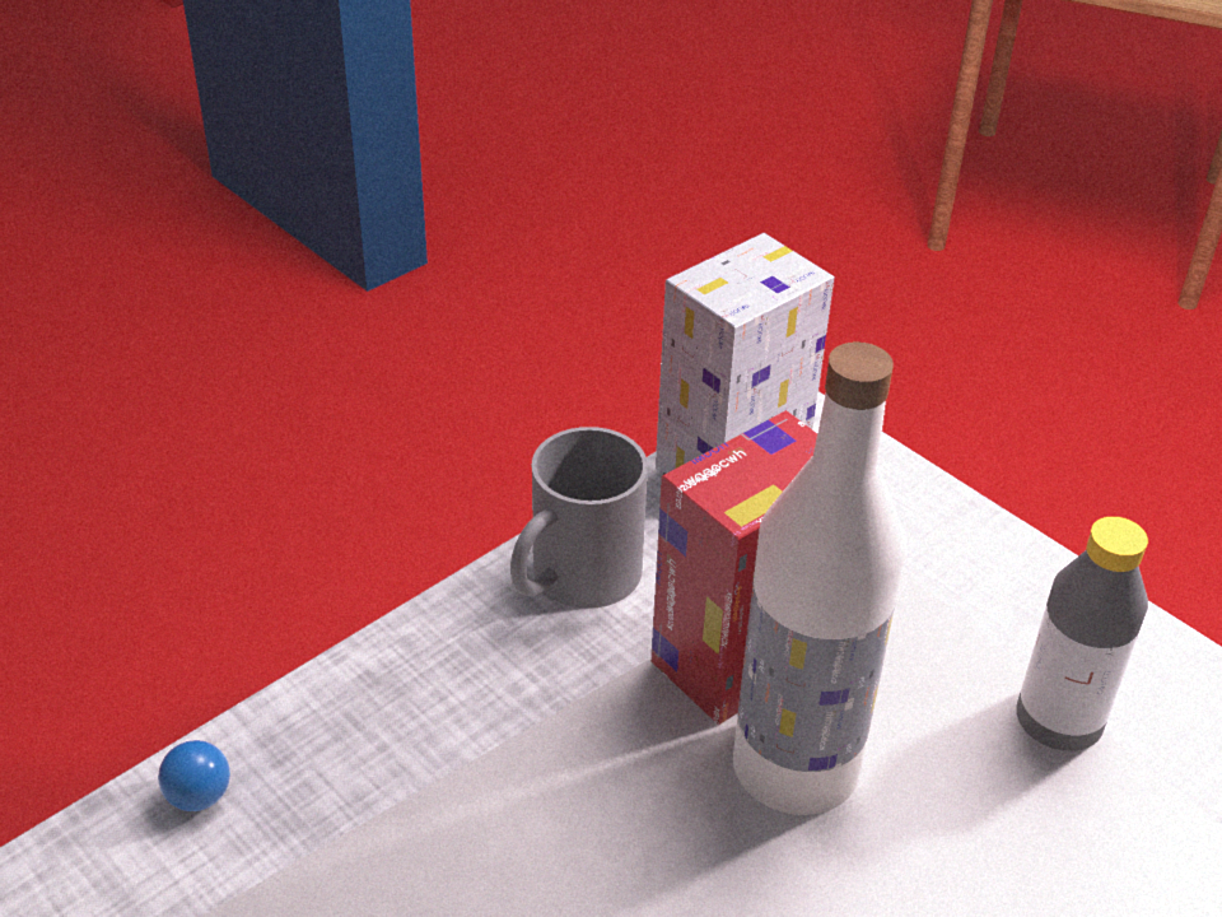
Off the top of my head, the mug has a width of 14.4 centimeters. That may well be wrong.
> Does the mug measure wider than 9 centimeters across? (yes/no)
no
